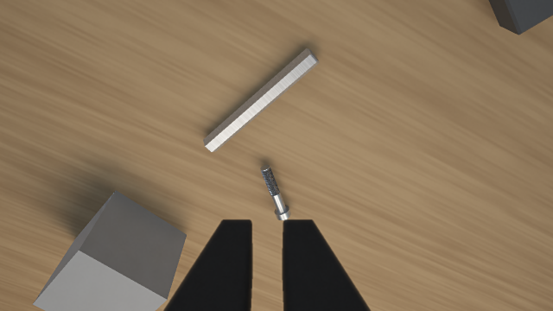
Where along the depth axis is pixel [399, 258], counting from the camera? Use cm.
26.9 centimetres
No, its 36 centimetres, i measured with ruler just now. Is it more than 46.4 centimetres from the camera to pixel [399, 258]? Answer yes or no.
No
